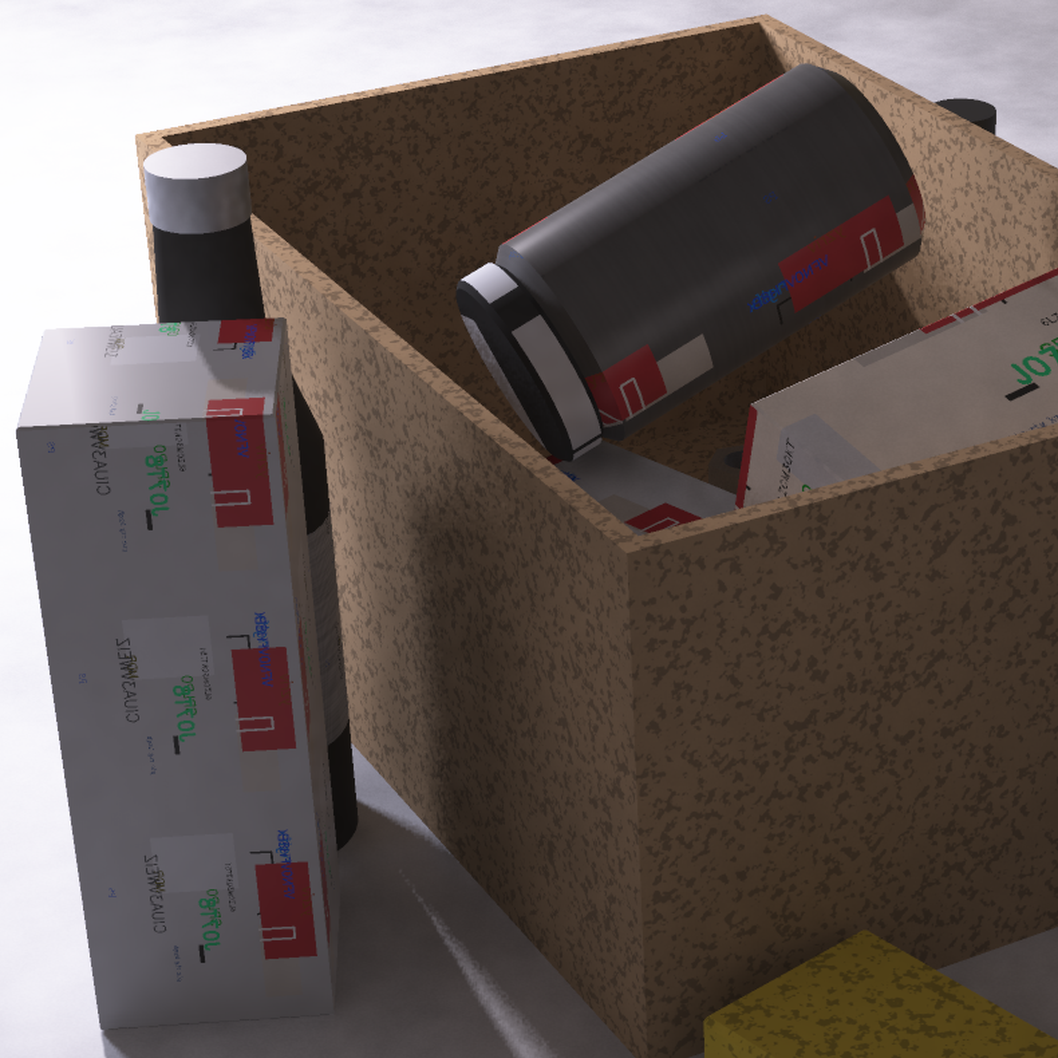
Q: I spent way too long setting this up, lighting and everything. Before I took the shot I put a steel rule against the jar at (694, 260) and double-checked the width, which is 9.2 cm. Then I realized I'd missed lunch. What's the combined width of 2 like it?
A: It works out to 18.4 cm.
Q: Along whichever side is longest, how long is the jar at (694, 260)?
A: 19.2 cm.
